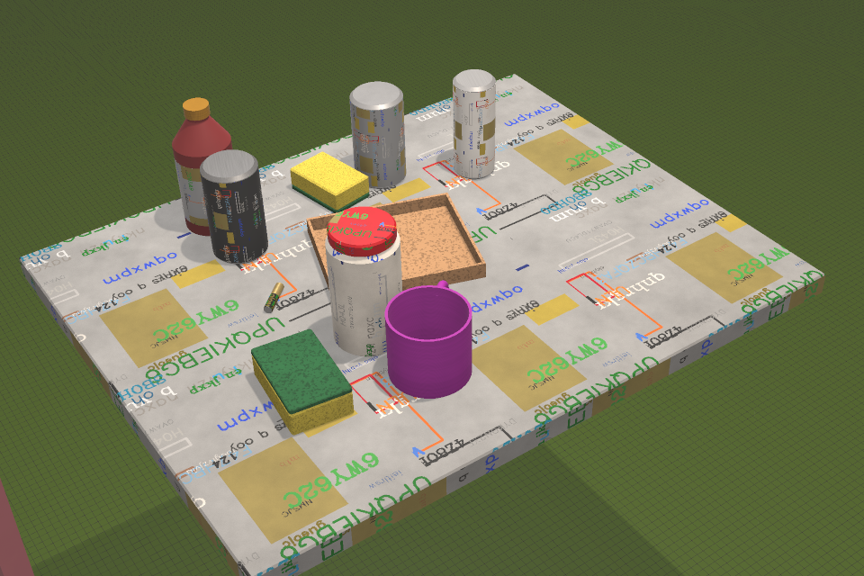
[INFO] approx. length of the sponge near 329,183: 0.09m.
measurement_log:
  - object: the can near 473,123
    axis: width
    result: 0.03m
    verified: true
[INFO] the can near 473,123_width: 0.03m.
